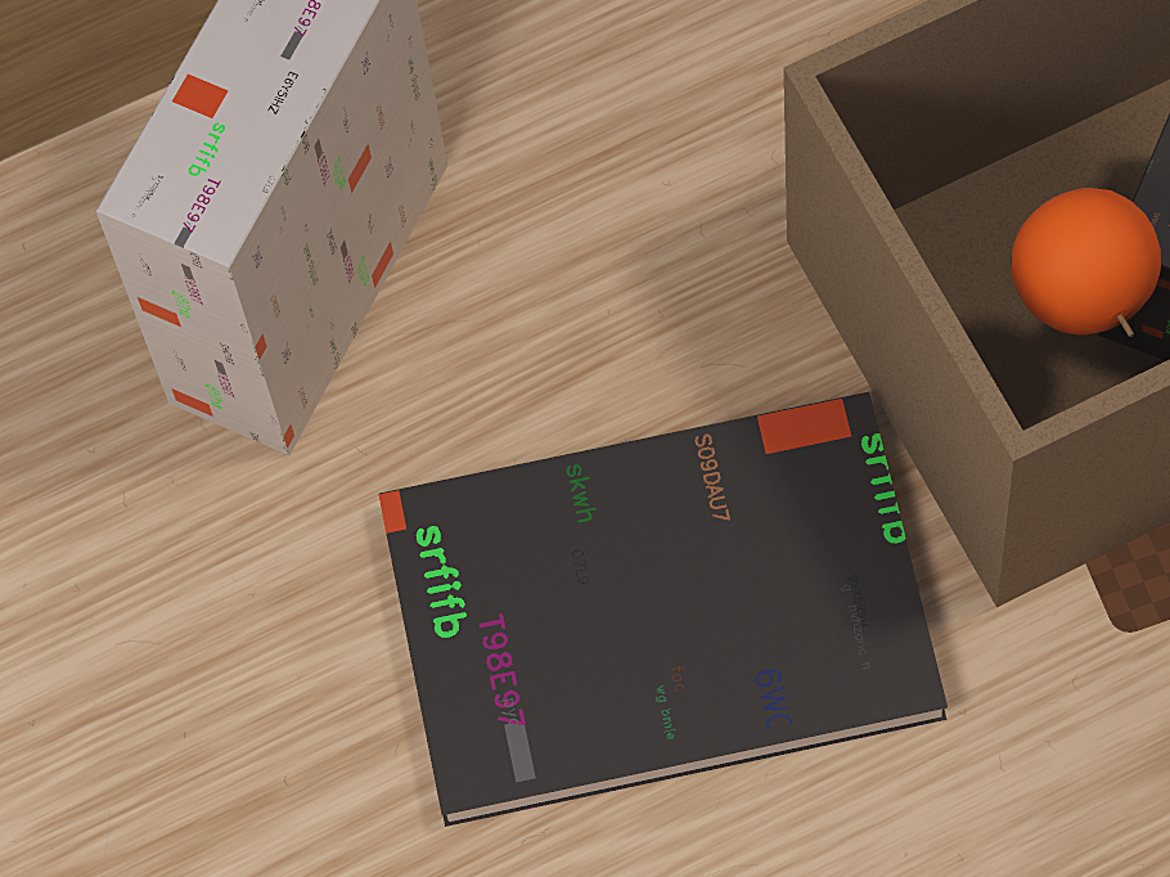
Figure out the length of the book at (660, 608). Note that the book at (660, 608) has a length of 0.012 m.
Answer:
0.012 m can't be right. It looks like about 0.22 m.
